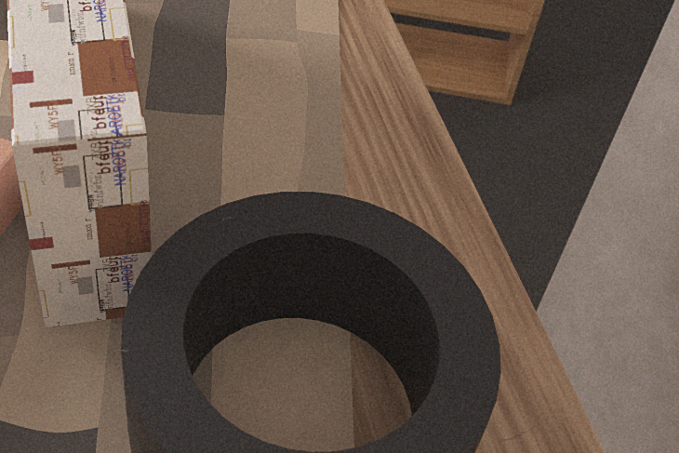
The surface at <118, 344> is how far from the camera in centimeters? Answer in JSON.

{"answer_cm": 34.2}

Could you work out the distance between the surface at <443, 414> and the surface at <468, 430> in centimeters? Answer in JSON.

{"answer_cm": 0.8}

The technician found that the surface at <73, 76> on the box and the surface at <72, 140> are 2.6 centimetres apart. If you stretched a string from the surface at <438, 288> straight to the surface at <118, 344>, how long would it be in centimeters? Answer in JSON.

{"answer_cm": 11.3}

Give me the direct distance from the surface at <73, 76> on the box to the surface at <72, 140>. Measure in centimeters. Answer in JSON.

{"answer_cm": 2.6}

